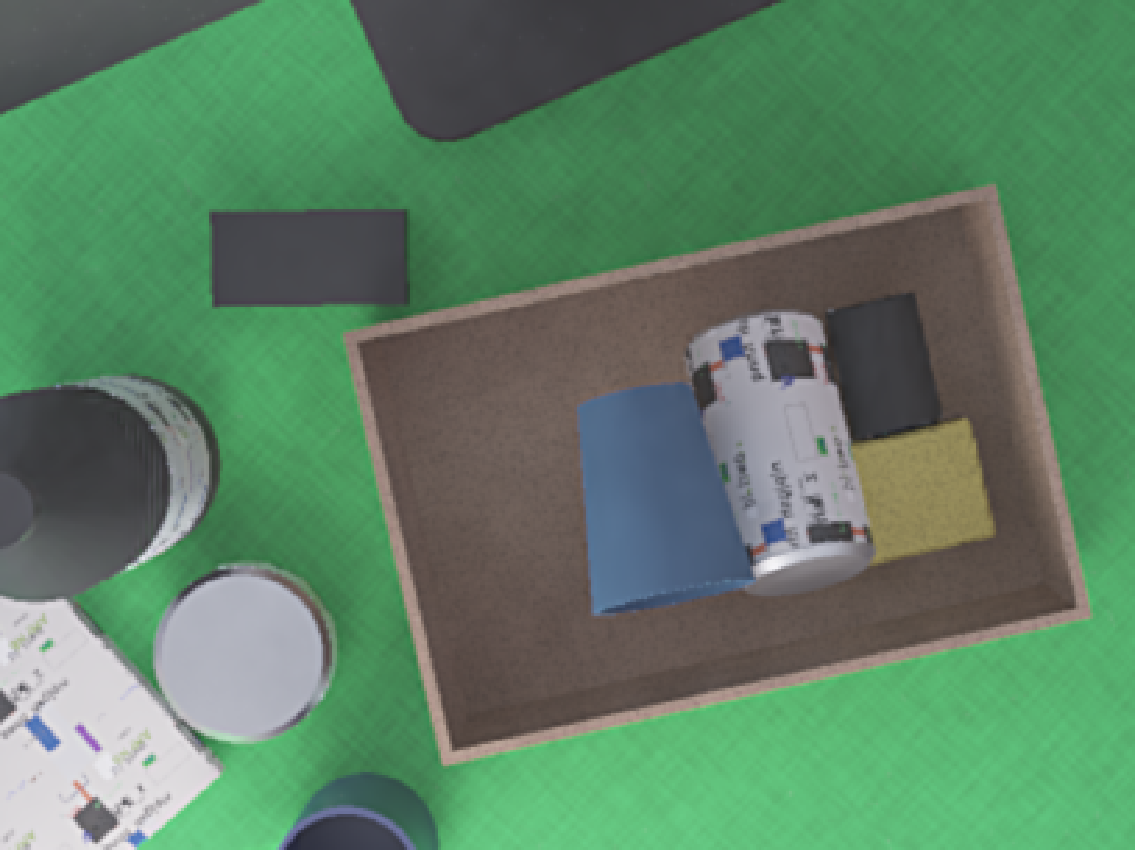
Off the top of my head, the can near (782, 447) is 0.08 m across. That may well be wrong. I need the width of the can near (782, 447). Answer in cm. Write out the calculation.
Depth ~ 139.9 cm
Endpoints: (717, 466), (847, 434)
Span in pixels = sqrt((847 - 717)**2 + (466 - 434)**2) = 134 px
Focal length ~ 3040 px
Physical span = depth * span in pixels / focal length = 139.9 * 134 / 3040 = 6.2 cm
